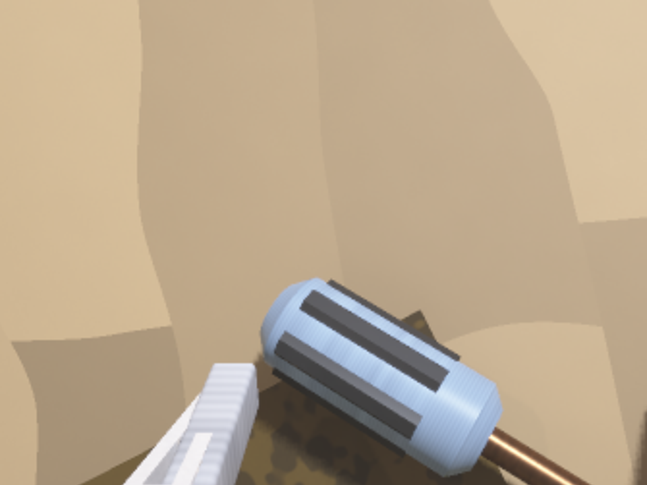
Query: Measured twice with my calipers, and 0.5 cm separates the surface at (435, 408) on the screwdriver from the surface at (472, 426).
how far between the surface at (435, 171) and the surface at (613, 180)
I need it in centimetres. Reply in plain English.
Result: A straight line from the surface at (435, 171) to the surface at (613, 180) would be 2.7 cm long.
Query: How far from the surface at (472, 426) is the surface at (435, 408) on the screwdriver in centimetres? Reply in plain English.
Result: The direct distance between the surface at (435, 408) on the screwdriver and the surface at (472, 426) works out to 0.5 cm.
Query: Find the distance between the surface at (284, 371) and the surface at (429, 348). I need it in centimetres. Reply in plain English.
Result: The 3D distance between the surface at (284, 371) and the surface at (429, 348) comes to 2 cm.
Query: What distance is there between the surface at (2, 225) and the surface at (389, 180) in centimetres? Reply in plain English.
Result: Measured point to point, the surface at (2, 225) and the surface at (389, 180) are 6.6 cm apart.
